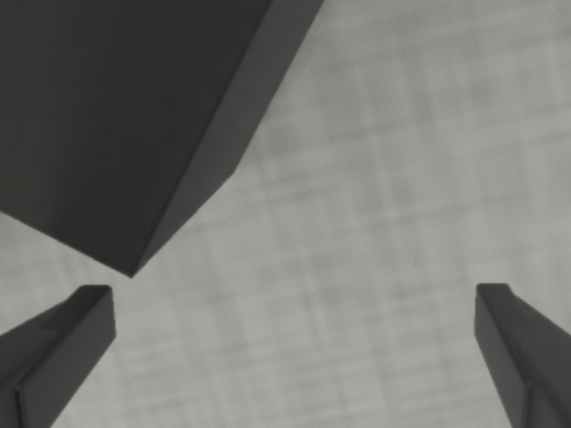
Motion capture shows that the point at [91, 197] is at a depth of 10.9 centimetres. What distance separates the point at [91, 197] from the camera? 10.9 centimetres
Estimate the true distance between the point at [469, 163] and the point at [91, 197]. roughly 11.3 centimetres
